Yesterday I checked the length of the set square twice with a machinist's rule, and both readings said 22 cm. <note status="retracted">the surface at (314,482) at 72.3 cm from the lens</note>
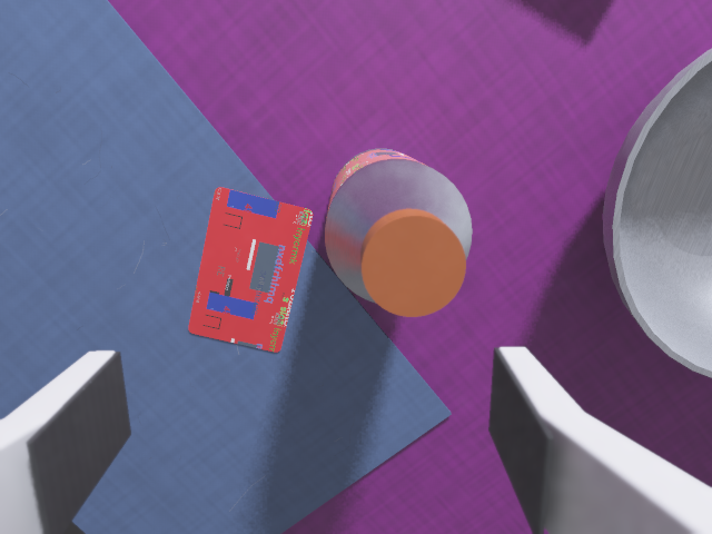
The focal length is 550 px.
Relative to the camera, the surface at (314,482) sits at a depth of 34.2 cm.
